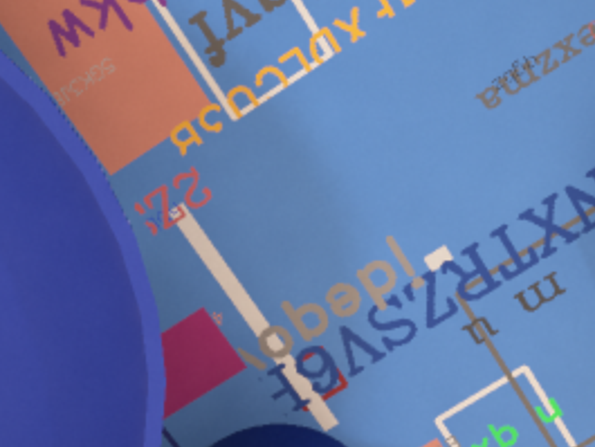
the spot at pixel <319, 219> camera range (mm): 193
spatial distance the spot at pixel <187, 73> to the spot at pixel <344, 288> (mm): 59
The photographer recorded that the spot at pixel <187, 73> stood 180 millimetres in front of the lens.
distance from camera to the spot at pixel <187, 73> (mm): 180
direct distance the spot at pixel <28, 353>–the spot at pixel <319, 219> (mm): 69
